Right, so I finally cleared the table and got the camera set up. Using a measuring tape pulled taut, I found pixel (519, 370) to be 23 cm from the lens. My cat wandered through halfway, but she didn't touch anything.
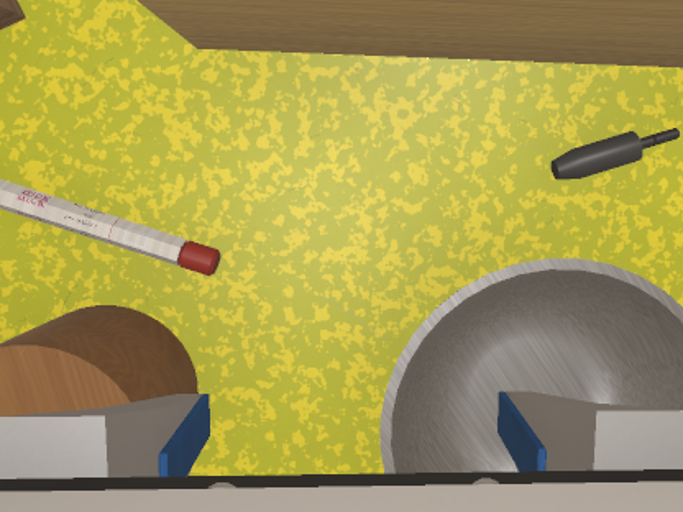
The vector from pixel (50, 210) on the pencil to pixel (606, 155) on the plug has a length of 21.7 cm.
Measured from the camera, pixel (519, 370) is 23 cm away.
